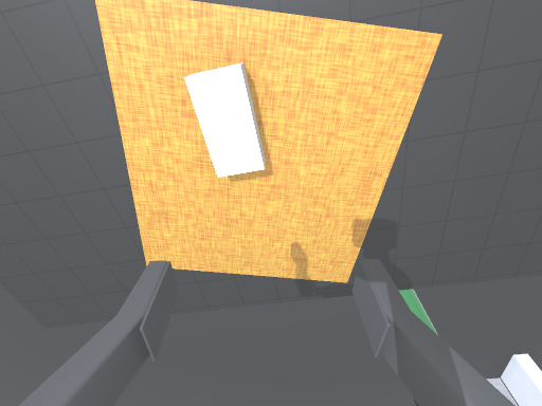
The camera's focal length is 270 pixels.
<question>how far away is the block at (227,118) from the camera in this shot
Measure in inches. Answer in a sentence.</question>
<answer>I'd say 9.8 inches.</answer>
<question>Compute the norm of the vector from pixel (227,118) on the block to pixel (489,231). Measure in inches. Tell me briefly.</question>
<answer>~14.2 inches</answer>
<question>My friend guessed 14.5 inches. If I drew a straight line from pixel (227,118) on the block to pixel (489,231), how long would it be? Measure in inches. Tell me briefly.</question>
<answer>approx 14.2 inches</answer>
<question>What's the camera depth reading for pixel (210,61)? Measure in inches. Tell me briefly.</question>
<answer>Somewhere near 9.7 inches.</answer>
